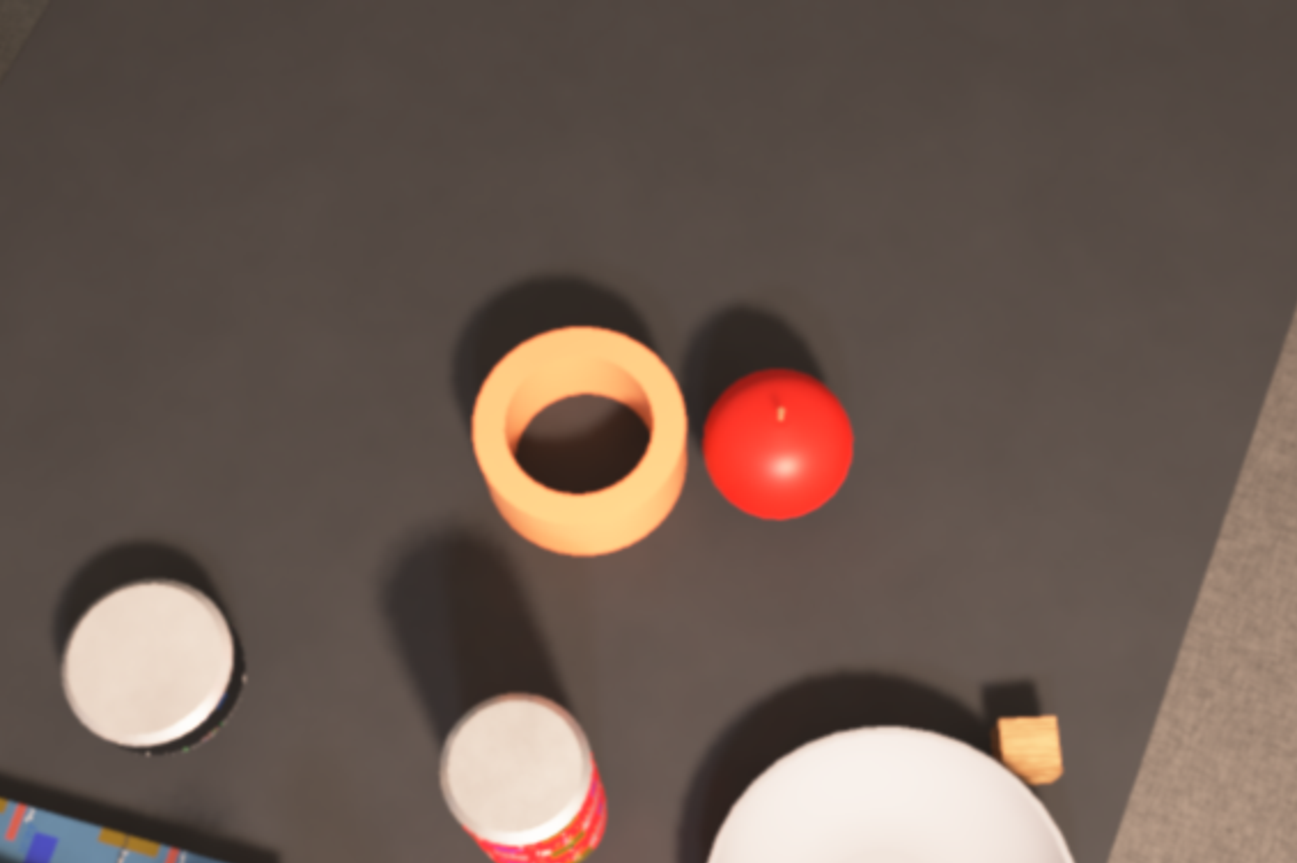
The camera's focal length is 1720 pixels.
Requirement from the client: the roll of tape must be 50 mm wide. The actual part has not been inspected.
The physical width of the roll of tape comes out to 107 mm.
